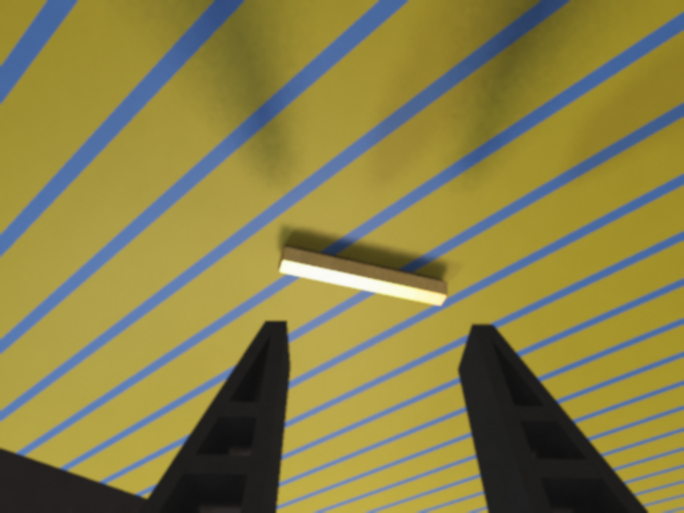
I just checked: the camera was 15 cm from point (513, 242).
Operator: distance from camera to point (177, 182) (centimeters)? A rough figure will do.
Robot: 13 cm.
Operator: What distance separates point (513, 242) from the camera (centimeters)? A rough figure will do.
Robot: 15 cm.
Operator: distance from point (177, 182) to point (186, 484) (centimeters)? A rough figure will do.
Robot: 8 cm.
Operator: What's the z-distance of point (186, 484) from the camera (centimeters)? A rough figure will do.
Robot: 9 cm.
